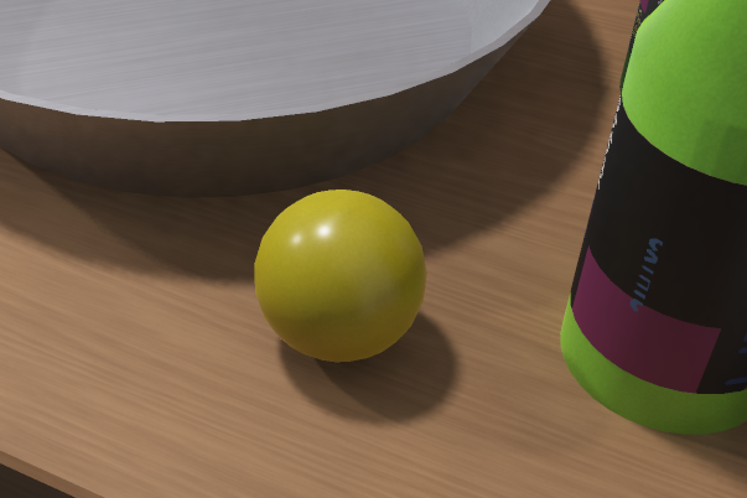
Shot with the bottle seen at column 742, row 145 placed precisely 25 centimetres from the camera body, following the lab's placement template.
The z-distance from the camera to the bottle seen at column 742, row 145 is 25 centimetres.
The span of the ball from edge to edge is 5 centimetres.
